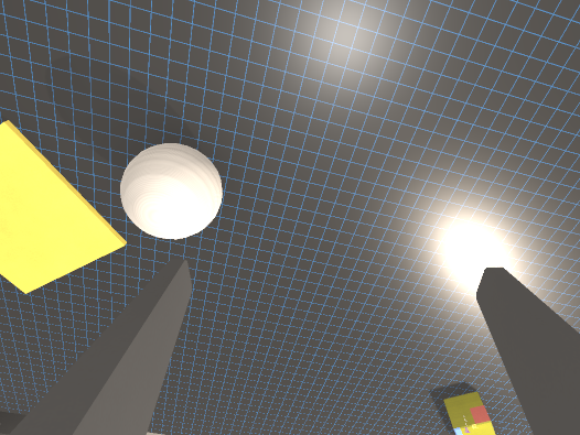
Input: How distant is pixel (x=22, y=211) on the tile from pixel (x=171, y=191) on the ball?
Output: 0.12 metres
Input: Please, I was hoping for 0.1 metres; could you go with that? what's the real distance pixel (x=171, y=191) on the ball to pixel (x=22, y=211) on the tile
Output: 0.12 metres
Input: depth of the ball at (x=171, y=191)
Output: 0.156 metres
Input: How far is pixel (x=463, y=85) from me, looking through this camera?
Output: 0.168 metres
